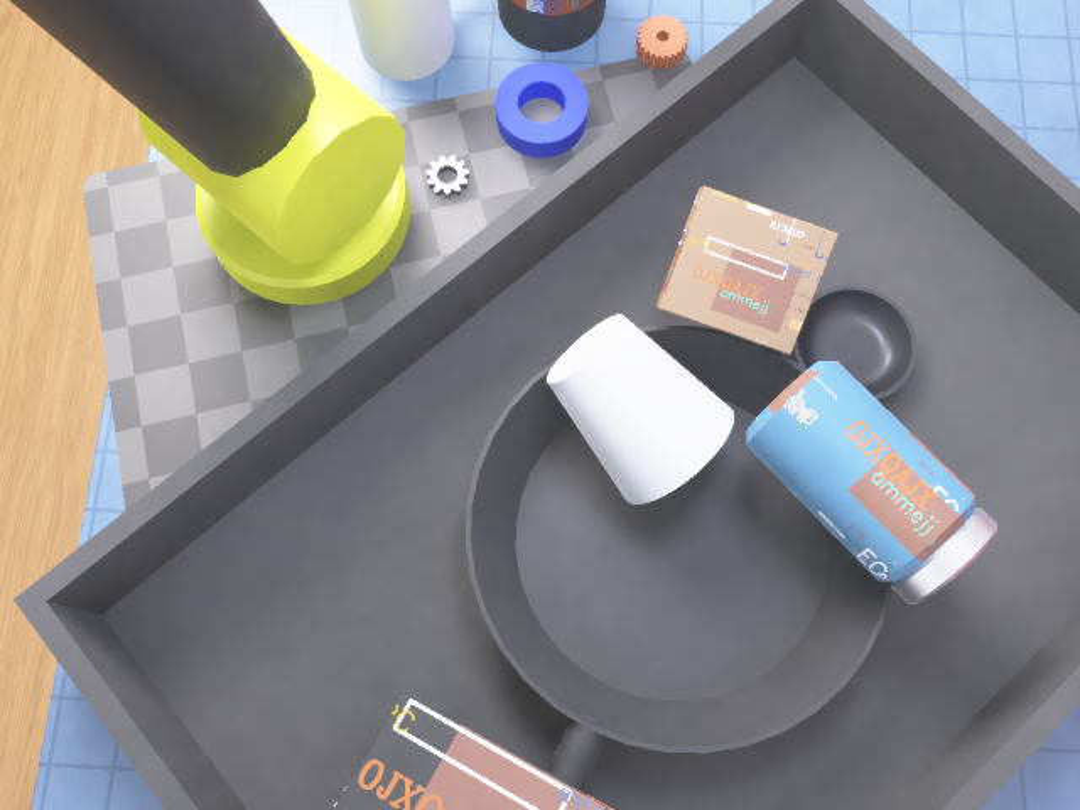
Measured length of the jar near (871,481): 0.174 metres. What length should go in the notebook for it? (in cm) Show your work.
Physical size = 17.4 cm (as stated)
Answer: 17.4 cm
